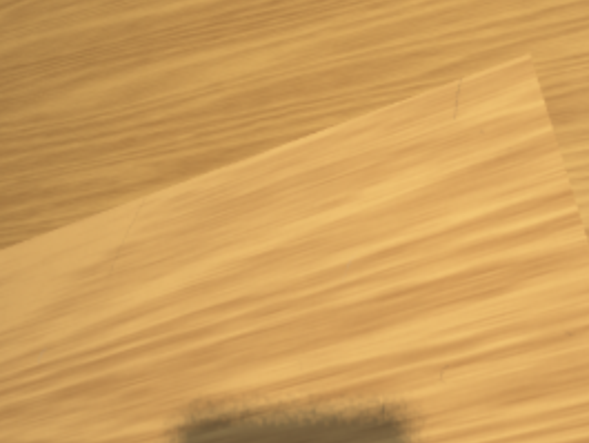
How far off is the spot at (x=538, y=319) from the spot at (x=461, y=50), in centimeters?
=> Estimated: 11 cm.
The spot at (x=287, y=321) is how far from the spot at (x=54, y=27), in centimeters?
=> Straight line: 20.5 cm.
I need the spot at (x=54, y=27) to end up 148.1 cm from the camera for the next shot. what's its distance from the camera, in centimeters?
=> 35.4 cm.
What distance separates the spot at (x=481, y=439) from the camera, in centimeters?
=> Close to 20.9 cm.
